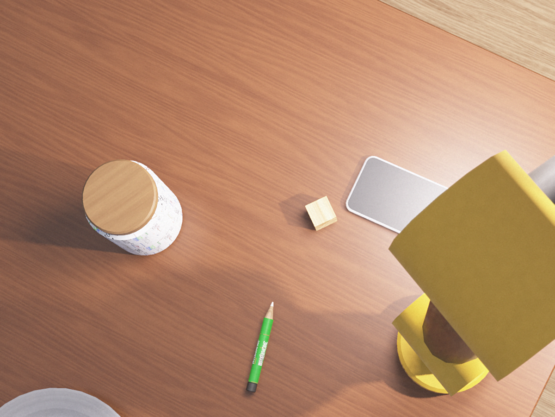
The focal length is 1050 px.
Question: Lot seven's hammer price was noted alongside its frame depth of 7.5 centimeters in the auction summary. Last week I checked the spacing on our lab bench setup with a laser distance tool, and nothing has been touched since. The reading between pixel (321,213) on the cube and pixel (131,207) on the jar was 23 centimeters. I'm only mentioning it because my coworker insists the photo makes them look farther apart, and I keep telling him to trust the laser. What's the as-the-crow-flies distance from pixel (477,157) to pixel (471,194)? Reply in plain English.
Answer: 73.9 centimeters

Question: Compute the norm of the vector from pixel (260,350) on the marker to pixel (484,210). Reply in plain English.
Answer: Straight line: 72.7 centimeters.

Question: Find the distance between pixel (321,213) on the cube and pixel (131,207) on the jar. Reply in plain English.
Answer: It's 23 centimeters.

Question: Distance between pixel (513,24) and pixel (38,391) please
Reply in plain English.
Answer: It comes to 131.8 centimeters.

